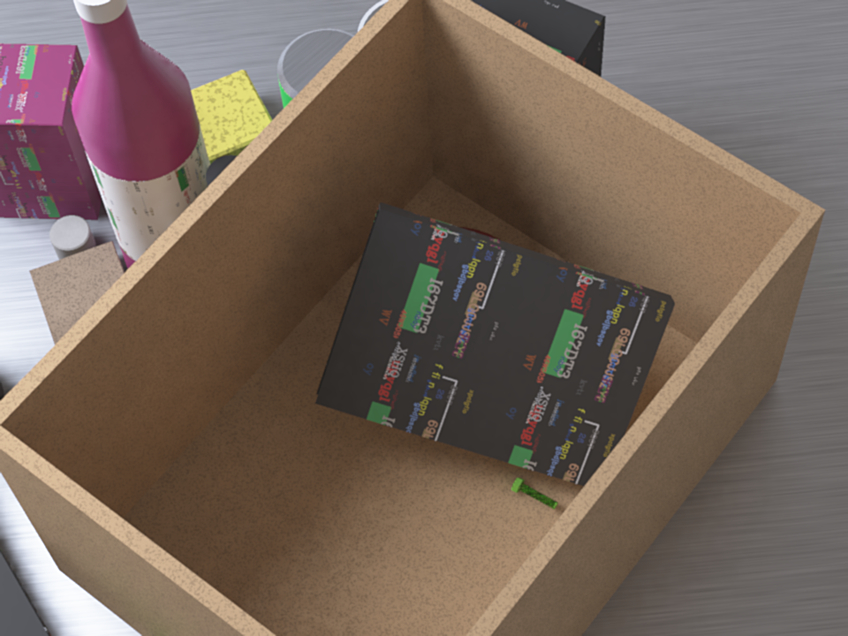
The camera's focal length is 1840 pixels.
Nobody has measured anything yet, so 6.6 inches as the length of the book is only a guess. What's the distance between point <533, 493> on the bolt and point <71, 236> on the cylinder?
Roughly 14.9 inches

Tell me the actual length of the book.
Roughly 7.8 inches

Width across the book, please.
Roughly 5.5 inches

